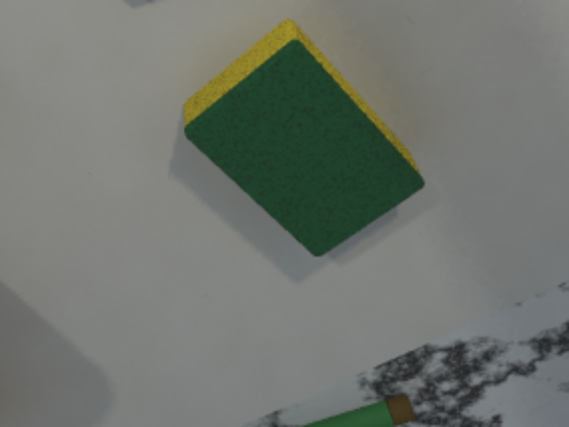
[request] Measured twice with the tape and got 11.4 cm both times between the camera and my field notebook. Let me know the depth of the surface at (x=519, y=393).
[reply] 54.5 cm
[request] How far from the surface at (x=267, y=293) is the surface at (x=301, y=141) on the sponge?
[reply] 12.2 cm
